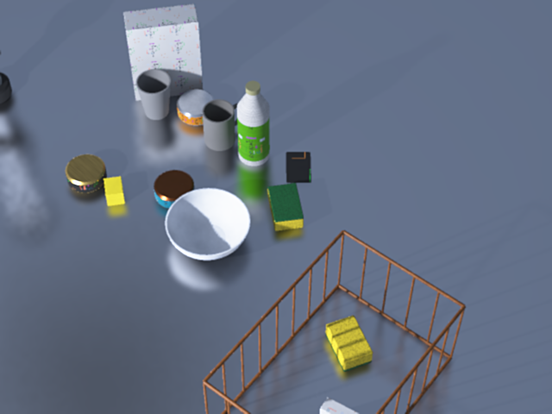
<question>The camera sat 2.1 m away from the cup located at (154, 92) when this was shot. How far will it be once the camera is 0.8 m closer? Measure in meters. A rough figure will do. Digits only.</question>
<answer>1.3</answer>
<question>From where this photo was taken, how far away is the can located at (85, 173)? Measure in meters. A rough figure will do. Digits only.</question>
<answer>2</answer>
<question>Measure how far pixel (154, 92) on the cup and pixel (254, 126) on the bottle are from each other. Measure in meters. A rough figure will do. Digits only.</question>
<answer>0.3</answer>
